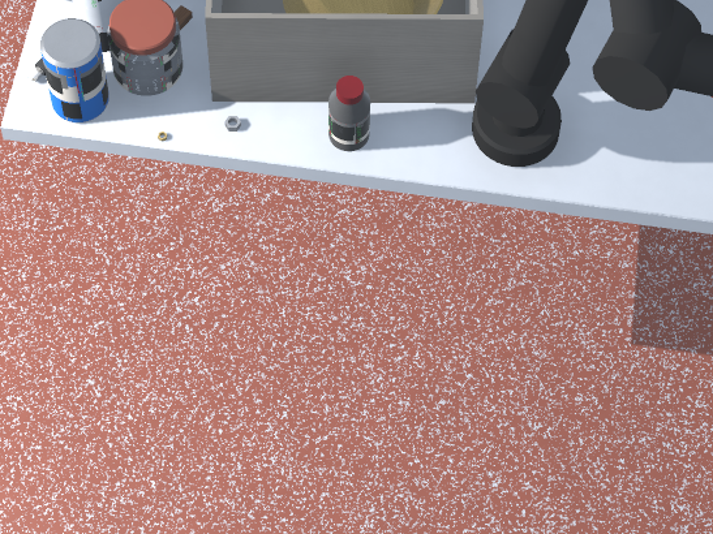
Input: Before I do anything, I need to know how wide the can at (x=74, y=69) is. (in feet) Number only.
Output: 0.2
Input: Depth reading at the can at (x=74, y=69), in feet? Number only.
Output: 7.4
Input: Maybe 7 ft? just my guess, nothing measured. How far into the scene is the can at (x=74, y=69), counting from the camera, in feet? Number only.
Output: 7.4
